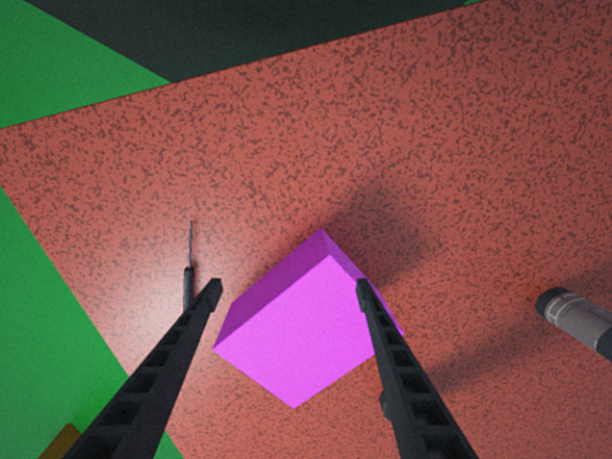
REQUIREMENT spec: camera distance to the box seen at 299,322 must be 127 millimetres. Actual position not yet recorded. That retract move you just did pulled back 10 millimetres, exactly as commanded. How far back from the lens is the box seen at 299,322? about 247 millimetres
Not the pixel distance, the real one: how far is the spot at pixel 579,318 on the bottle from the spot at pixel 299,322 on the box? about 376 millimetres
